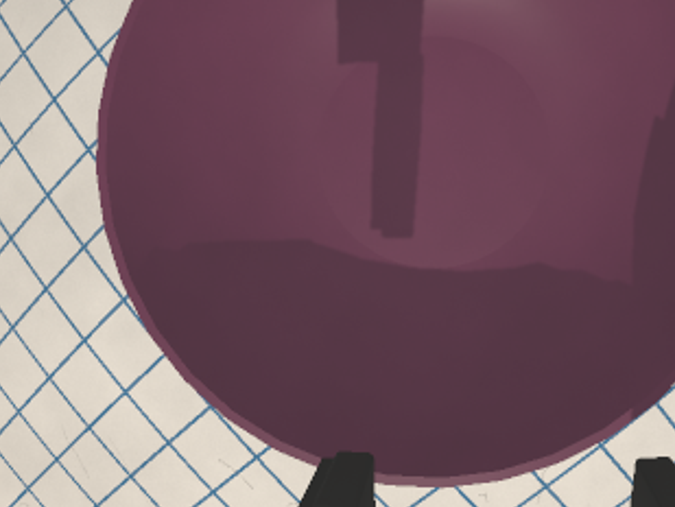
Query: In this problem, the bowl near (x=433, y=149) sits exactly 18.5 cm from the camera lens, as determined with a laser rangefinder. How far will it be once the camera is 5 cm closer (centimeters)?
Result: 13.5
